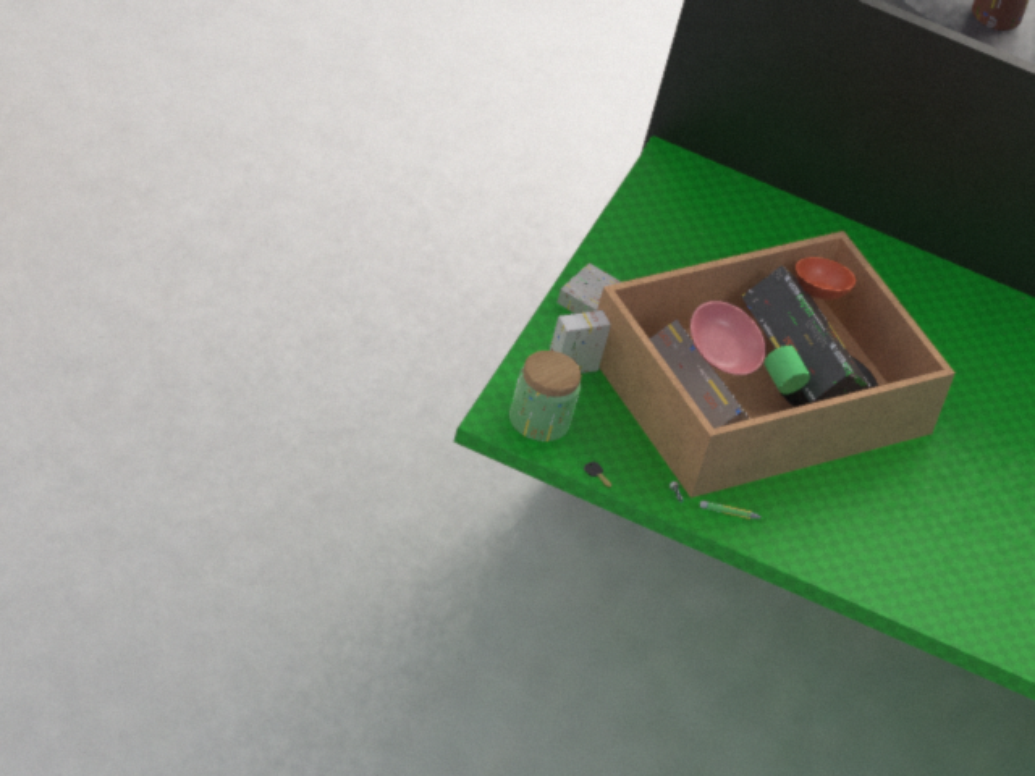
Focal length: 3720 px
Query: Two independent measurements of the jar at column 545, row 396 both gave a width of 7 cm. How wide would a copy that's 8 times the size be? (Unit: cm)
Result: 56 cm
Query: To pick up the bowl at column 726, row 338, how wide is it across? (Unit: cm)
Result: approximately 10 cm
